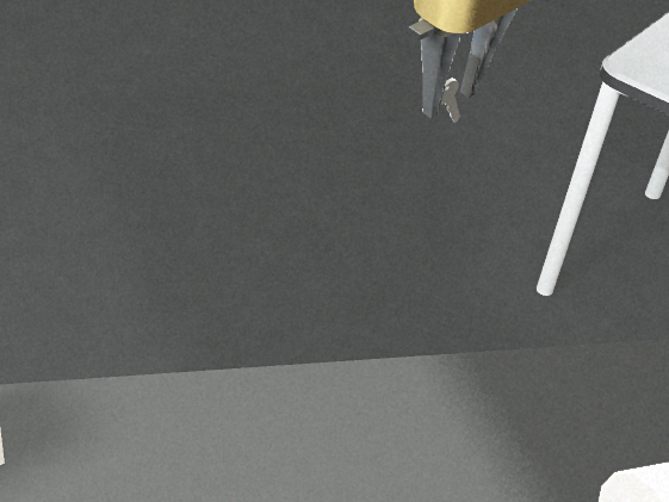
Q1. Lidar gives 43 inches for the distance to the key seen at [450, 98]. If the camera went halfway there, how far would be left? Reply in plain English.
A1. That comes to 21.5 inches.

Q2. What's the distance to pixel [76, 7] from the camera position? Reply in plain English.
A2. It's 131 inches away.

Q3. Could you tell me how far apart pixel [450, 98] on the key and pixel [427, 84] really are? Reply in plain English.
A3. Straight line: 1.9 inches.

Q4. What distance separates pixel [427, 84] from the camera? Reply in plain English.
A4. That's 41.4 inches.

